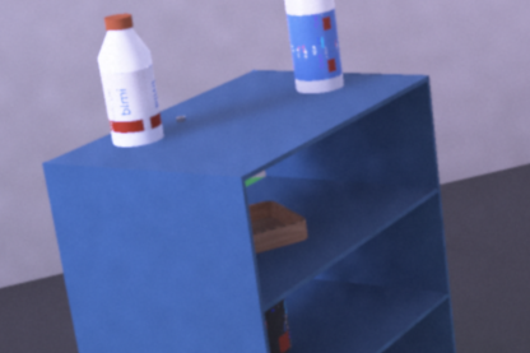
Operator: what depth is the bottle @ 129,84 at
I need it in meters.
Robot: About 1.62 m
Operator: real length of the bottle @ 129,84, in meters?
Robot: About 0.15 m
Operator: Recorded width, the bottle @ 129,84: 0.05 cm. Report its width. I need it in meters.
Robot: About 0.05 m, going by the photo. Is 0.05 cm a typo?
